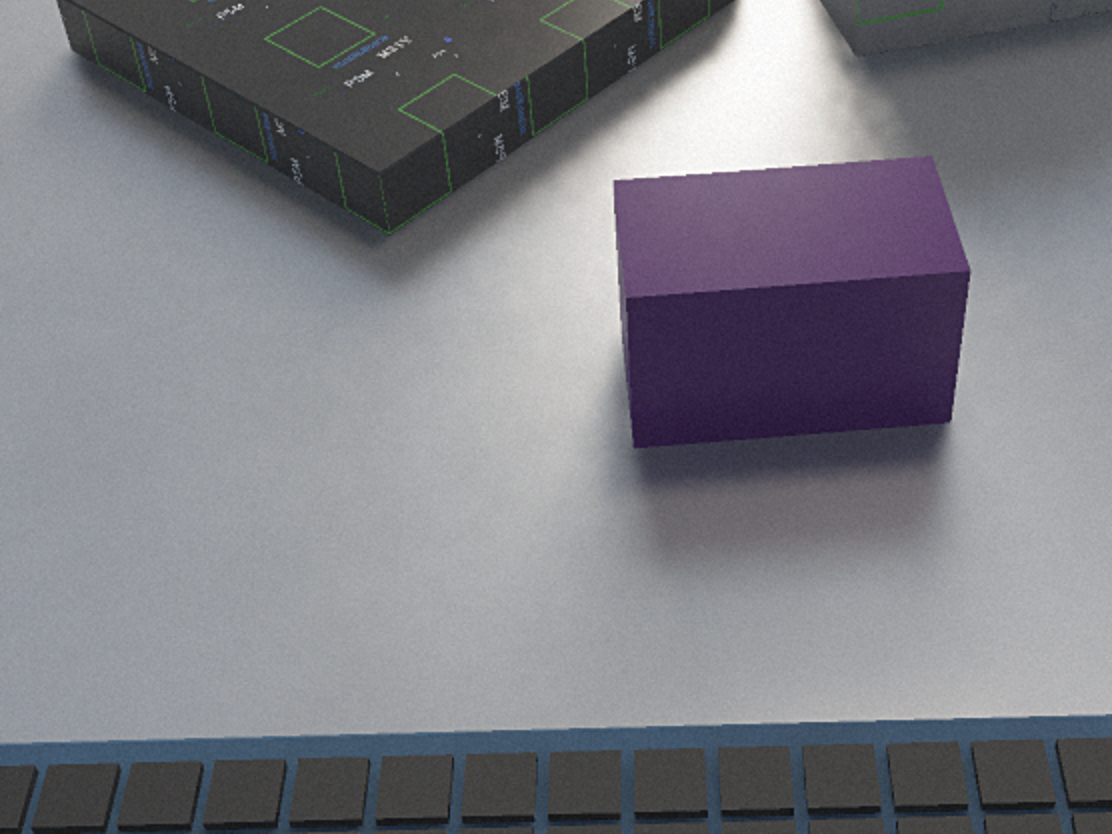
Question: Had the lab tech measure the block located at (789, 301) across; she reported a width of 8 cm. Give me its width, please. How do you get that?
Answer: Real size ~ 8.0 cm (as stated)
There's nothing to calculate: the width is 8.0 cm.
